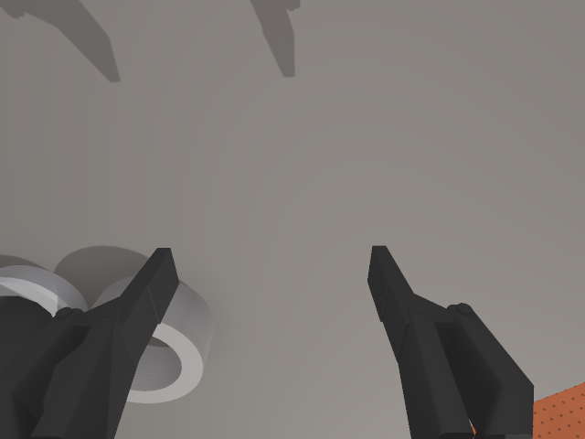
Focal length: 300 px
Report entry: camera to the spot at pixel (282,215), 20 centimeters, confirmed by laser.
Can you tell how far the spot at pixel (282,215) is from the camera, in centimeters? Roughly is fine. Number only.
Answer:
20
